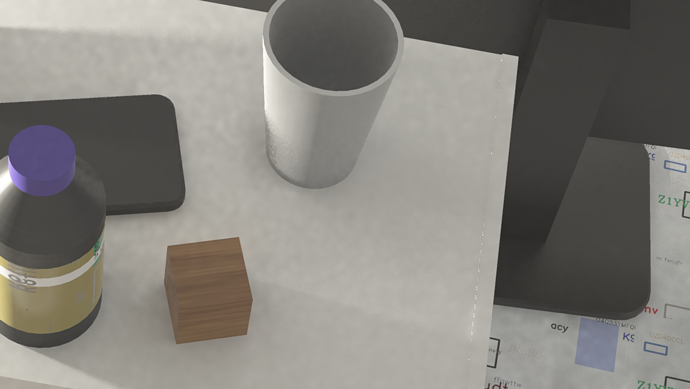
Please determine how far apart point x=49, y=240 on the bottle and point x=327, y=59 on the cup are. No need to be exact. I'd say 0.21 m.
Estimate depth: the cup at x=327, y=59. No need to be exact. About 1.06 m from the camera.
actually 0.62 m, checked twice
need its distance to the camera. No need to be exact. 0.62 m from the camera.
